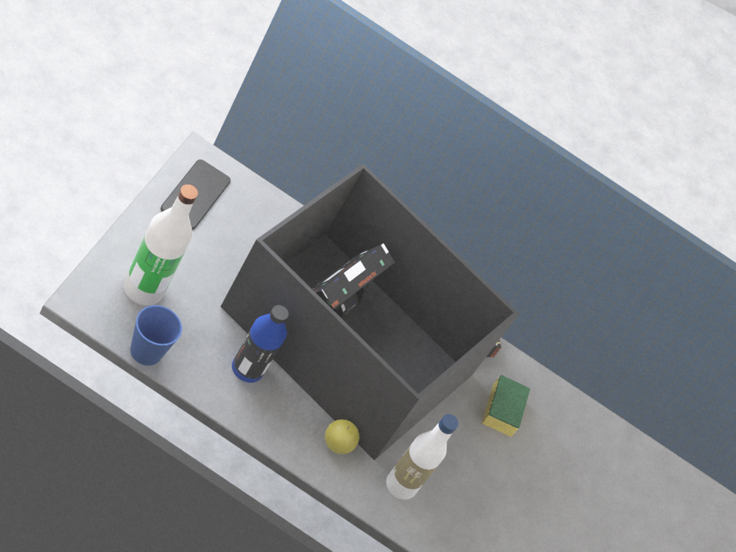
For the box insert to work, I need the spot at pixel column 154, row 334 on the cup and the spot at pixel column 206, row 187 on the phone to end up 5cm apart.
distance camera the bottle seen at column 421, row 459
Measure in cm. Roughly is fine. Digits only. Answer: 330
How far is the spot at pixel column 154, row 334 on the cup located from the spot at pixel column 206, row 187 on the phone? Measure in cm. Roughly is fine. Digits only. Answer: 37
